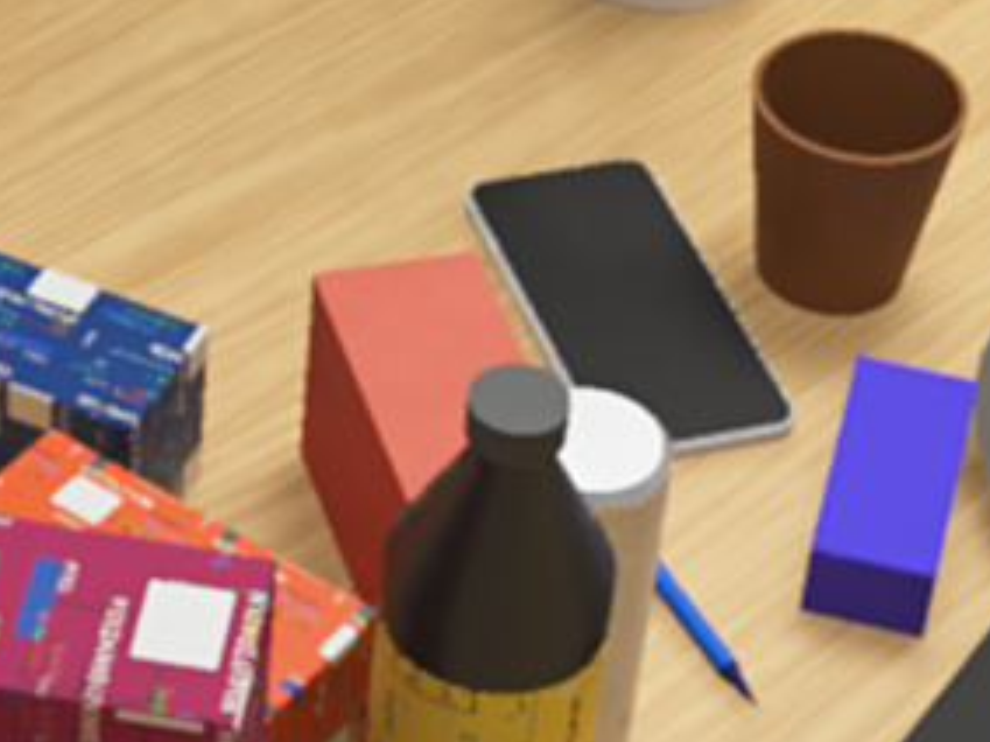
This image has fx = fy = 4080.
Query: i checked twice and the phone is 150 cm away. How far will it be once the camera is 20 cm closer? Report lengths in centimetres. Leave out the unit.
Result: 130
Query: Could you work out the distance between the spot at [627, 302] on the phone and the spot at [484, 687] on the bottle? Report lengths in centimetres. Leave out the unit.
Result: 34.2
